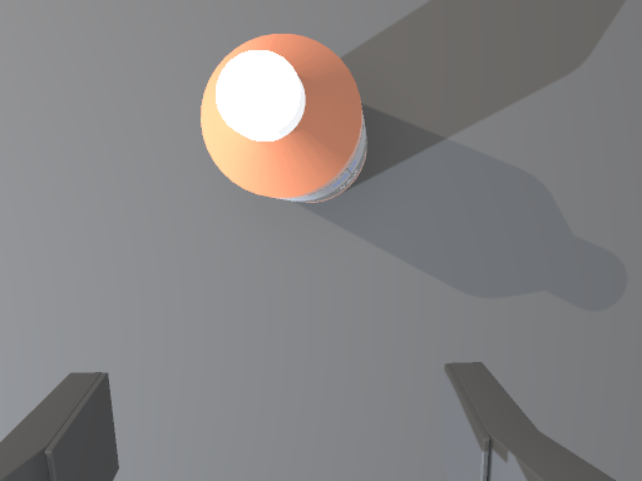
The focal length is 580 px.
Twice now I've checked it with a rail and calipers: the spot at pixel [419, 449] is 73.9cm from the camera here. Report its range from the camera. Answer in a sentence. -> In camera coordinates, the spot at pixel [419, 449] has a depth of 73.9cm.
